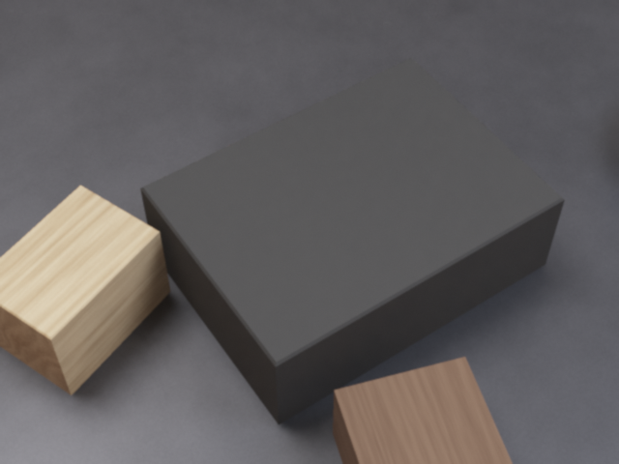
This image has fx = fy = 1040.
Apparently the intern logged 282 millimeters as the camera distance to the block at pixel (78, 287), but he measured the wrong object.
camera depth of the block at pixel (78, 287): 313 millimeters
